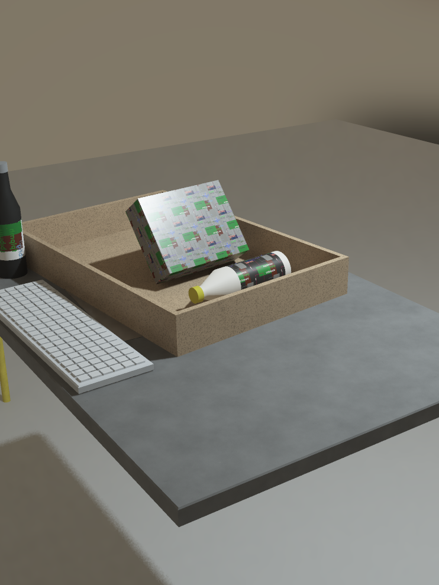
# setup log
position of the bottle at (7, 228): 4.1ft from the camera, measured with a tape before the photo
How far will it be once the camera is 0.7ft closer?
3.4ft
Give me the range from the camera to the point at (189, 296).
roughly 3.9ft
